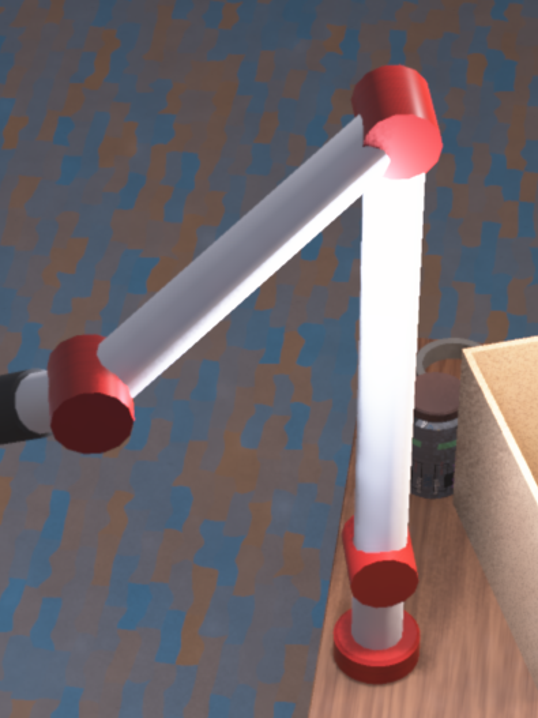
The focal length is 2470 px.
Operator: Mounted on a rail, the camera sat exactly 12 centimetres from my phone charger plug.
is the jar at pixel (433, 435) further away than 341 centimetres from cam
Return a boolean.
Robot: False
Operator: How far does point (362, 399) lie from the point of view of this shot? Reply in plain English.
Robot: In camera coordinates, point (362, 399) has a depth of 228 centimetres.
